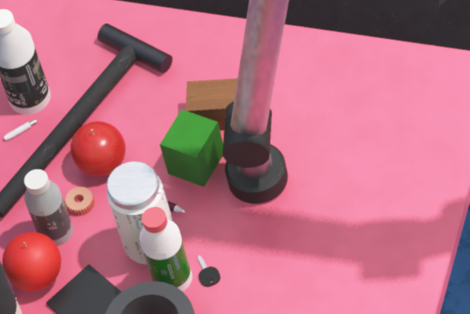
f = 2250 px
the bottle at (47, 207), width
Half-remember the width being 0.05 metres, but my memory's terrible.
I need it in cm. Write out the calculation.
Distance from the camera ~ 286.4 cm
Opposite edges: (30, 213), (63, 201)
Size in pixels = sqrt((63 - 30)**2 + (213 - 201)**2) = 35 px
True size = distance from the camera * size in pixels / focal length = 286.4 * 35 / 2250 = 4.5 cm
